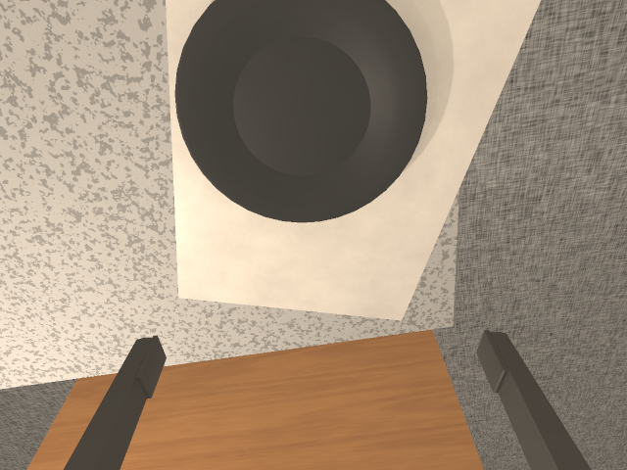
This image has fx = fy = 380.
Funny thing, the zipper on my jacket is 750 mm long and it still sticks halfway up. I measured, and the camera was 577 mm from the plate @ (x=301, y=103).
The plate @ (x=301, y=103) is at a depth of 577 mm.
